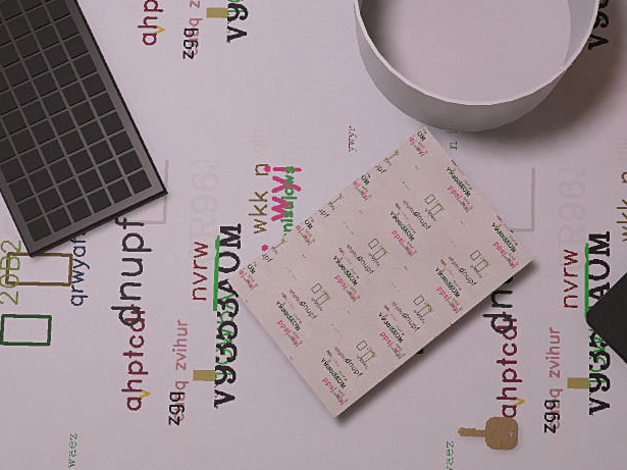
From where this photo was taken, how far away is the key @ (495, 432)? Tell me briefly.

Looks like 112 cm.

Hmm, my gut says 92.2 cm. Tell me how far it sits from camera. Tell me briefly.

It's roughly 112 cm from the lens.

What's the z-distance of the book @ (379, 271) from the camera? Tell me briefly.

Somewhere near 112.2 cm.

